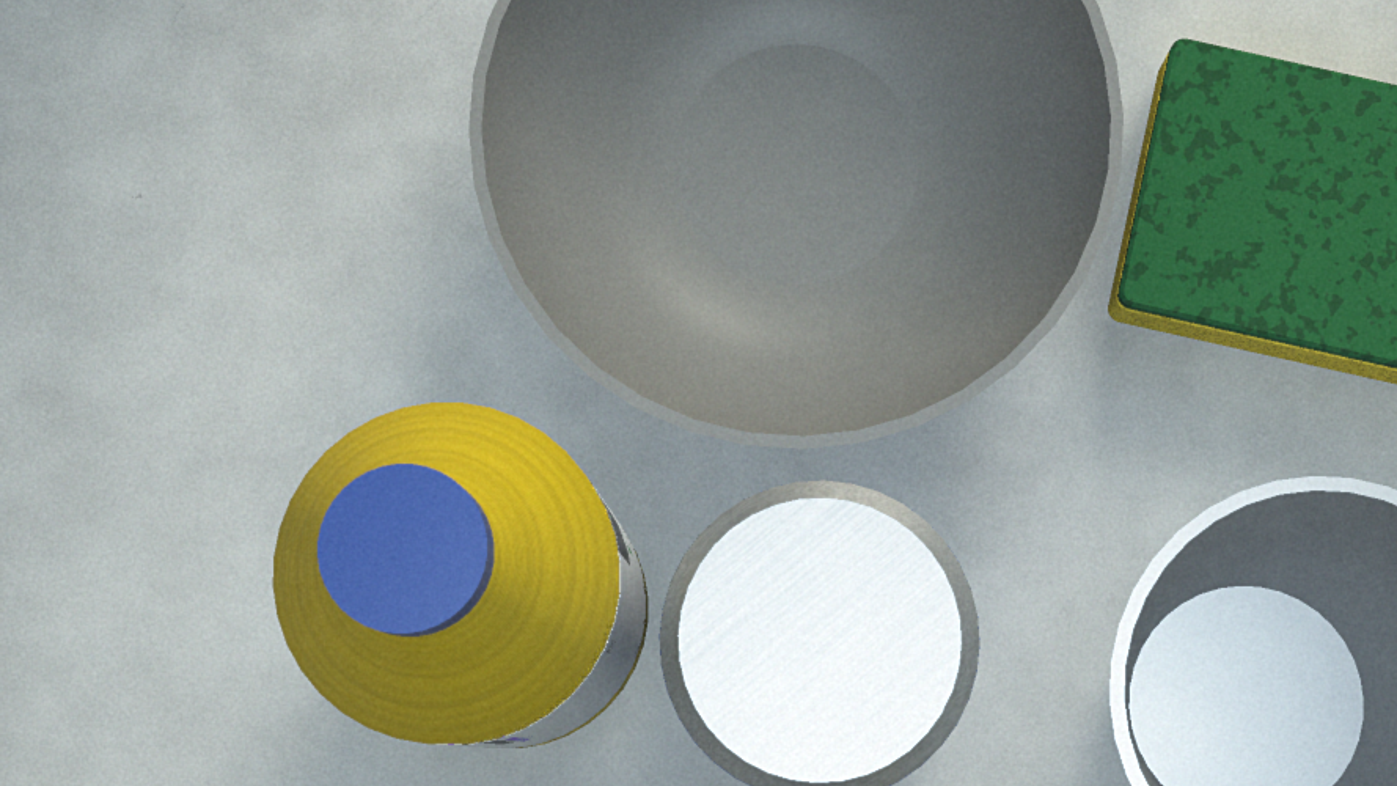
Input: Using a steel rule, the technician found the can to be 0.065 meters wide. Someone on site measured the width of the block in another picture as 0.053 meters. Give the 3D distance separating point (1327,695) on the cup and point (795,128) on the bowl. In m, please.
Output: 0.191 meters
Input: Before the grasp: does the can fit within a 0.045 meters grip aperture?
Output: no
